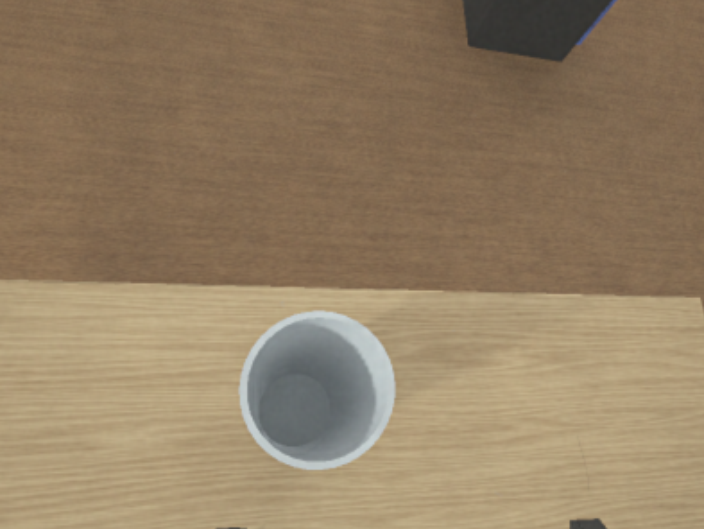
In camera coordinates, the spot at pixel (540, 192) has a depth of 1585 millimetres.
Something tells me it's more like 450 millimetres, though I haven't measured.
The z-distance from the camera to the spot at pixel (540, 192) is 1585 millimetres.
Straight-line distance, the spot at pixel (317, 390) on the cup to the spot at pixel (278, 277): 1012 millimetres.
